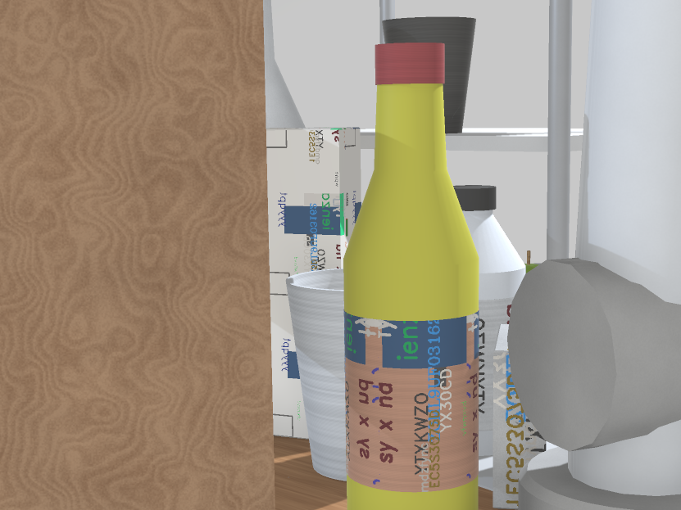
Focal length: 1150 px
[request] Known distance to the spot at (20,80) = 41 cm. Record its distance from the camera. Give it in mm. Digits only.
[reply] 410
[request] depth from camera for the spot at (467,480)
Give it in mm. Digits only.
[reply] 499
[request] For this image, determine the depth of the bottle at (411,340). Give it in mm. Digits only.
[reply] 480
